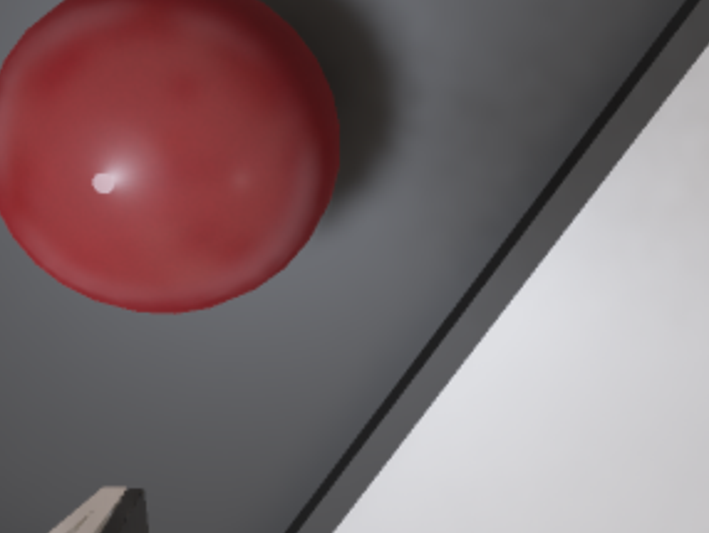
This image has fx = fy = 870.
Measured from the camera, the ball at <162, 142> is 14 cm away.
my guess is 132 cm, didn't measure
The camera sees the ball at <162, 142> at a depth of 14 cm.
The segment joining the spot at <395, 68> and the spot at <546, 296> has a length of 7 cm.
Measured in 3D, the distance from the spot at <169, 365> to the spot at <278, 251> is 8 cm.
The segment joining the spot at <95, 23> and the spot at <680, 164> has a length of 13 cm.
